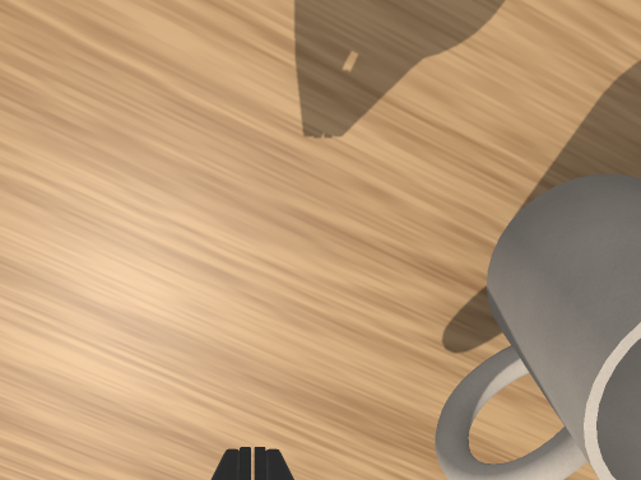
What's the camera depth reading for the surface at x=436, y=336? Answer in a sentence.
Its depth is about 263 millimeters.
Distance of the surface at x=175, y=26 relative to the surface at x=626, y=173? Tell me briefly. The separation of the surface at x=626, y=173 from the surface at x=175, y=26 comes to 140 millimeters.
140 millimeters, going by the figure you gave.
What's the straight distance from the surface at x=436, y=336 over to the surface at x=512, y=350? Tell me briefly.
27 millimeters
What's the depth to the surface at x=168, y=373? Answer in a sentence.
The camera is 247 millimeters from the surface at x=168, y=373.
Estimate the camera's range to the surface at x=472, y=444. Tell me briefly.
268 millimeters.
